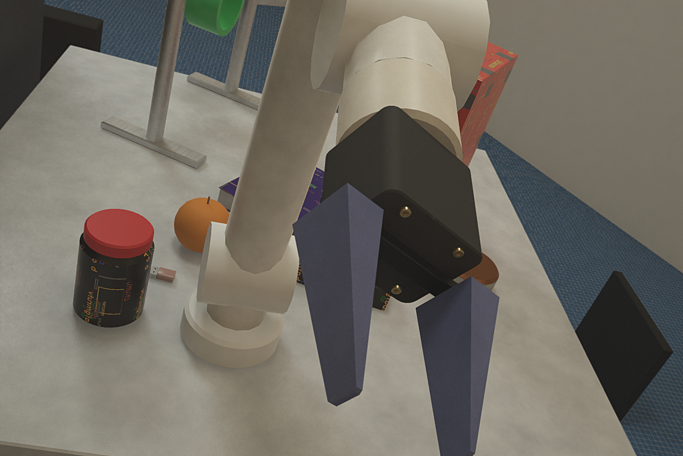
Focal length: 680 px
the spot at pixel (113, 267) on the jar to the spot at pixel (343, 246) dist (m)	0.448
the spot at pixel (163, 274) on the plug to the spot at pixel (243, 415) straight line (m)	0.205
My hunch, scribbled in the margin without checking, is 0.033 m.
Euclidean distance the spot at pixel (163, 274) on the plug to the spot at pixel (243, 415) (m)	0.205
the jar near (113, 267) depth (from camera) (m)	0.642
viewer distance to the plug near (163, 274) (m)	0.769
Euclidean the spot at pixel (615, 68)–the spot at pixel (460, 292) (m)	3.328
